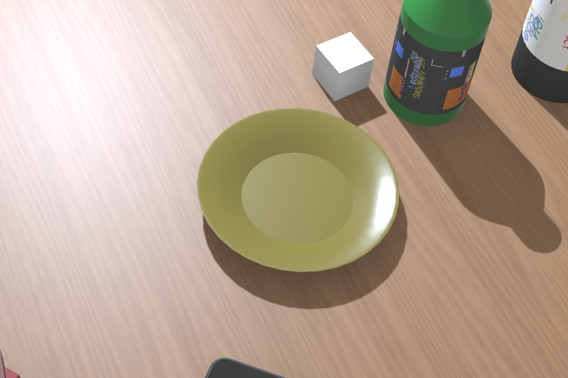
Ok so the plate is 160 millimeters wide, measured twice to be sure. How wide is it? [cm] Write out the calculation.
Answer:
Physical size = 16.0 cm (given)
So the width is 16.0 cm.
